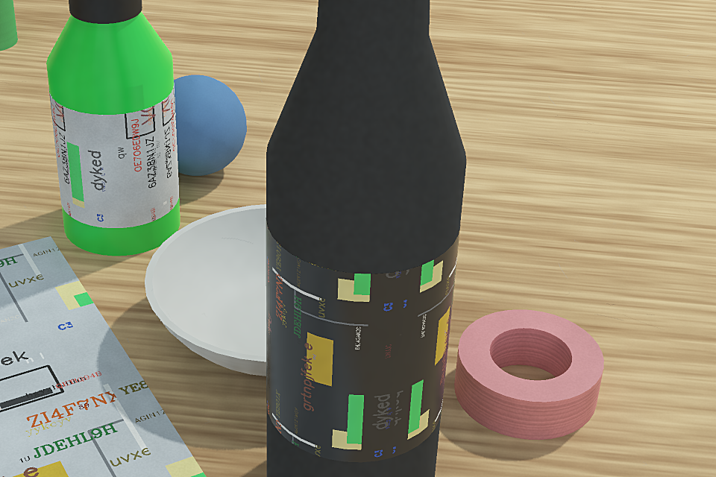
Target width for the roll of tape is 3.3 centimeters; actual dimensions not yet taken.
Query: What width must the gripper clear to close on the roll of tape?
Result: 5.5 centimeters
